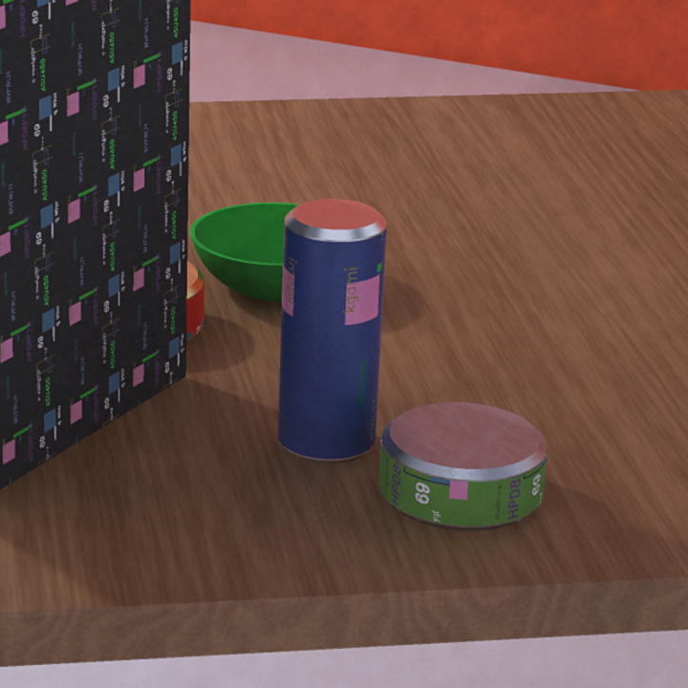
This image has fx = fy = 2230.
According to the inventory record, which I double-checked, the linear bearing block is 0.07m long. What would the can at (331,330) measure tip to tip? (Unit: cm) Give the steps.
Distance from the camera ≈ 117.5 cm
Opposite edges: (327, 462), (336, 199)
Apparent size = √((336 - 327)² + (462 - 199)²) = 263 px
True size = distance from the camera × apparent size / focal length = 117.5 × 263 / 2230 = 13.9 cm
